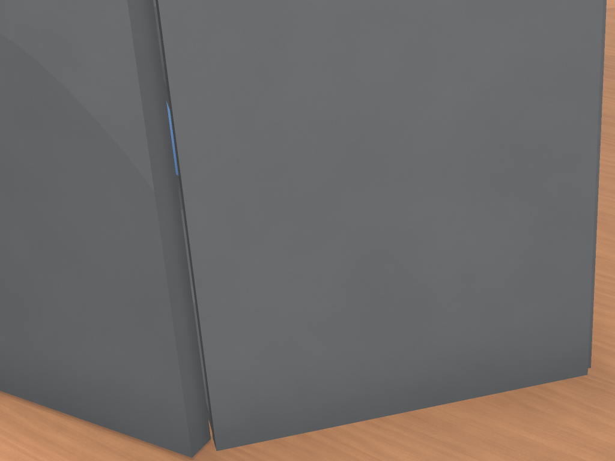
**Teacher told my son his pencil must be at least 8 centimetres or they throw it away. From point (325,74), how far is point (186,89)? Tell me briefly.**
5 centimetres or so.

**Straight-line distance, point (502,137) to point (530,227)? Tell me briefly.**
Just about 5 centimetres.

